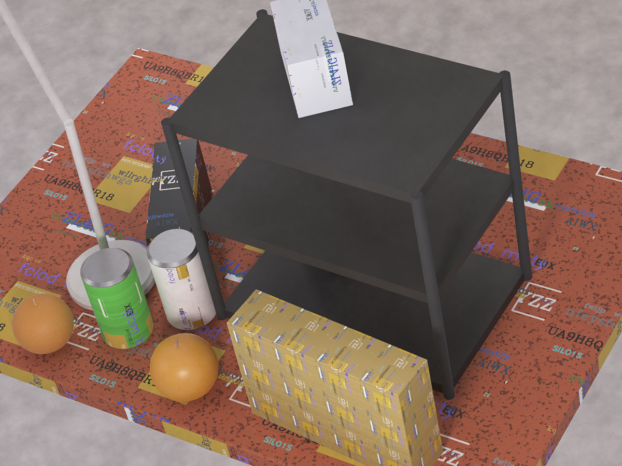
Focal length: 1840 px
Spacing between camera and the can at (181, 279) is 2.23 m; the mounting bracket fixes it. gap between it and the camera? 2.23 m
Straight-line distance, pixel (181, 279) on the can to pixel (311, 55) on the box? Approx. 0.38 m
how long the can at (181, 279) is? Approx. 0.13 m
